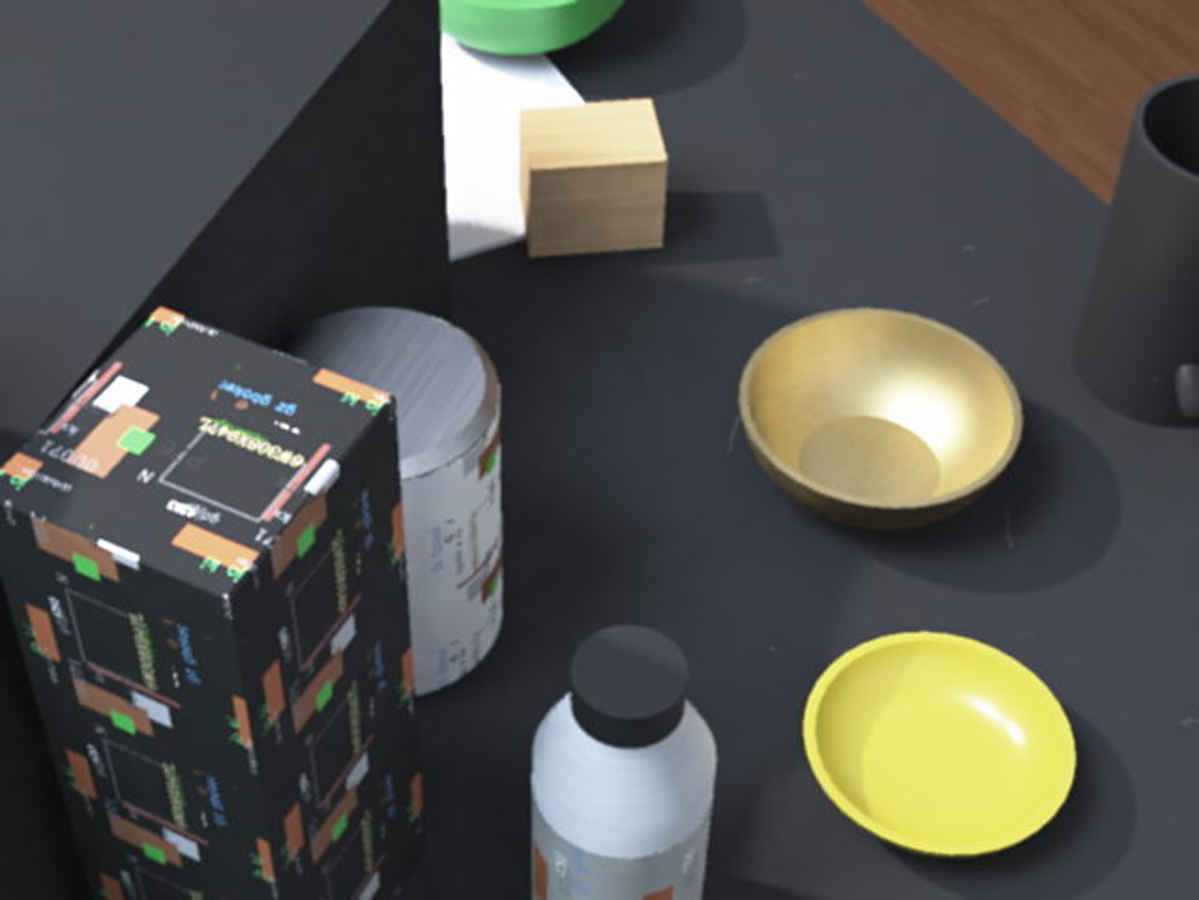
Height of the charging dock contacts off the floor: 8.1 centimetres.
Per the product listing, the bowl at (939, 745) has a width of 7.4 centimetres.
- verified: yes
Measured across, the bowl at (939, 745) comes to 7.4 centimetres.
